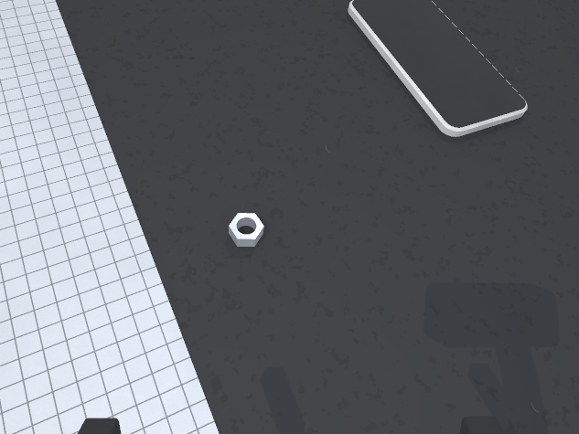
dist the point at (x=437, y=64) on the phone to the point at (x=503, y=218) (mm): 127
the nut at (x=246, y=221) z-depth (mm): 253
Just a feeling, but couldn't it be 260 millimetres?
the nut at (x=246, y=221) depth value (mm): 253
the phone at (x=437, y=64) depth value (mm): 336
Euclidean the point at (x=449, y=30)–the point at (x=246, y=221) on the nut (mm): 232
